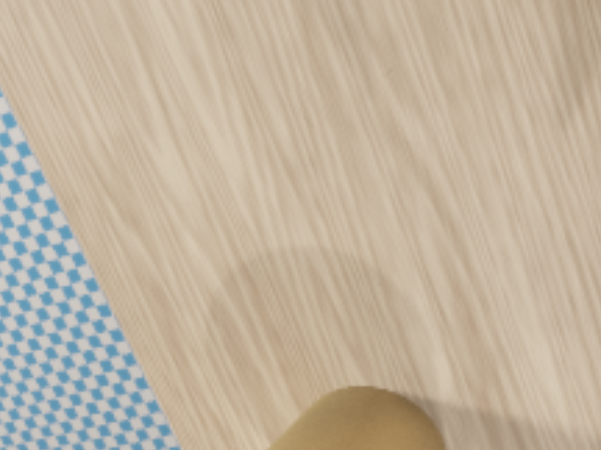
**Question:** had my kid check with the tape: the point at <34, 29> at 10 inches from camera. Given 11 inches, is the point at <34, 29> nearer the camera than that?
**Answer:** Yep.

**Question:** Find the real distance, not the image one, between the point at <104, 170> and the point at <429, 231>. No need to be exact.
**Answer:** 5 inches

